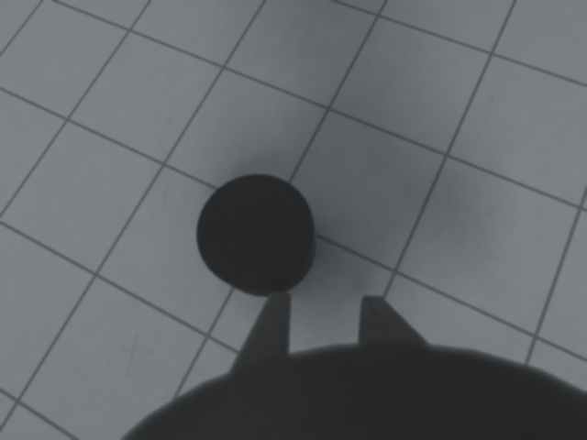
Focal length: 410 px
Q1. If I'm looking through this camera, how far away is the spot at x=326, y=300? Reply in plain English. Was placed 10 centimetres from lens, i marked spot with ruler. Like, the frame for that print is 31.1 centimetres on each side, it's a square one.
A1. The stated value is 10 centimetres.

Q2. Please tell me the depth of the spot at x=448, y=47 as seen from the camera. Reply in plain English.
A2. 11.7 centimetres.

